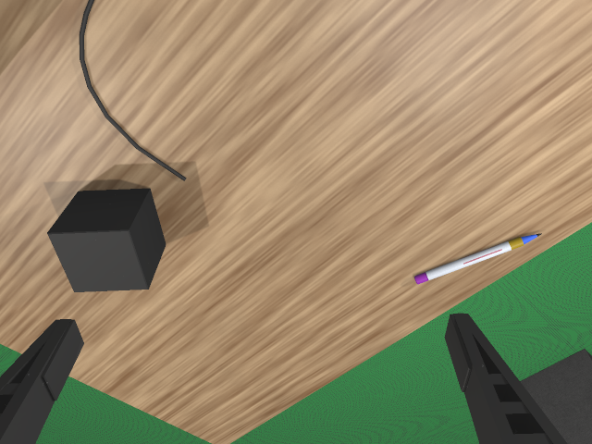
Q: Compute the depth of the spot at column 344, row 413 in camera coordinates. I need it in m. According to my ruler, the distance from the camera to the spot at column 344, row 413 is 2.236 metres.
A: 2.236 metres
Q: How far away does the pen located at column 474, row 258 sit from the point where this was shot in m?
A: 0.446 metres
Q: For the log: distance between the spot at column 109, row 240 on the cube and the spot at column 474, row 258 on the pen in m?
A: 0.32 metres
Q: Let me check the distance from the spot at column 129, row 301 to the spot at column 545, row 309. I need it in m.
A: 1.774 metres
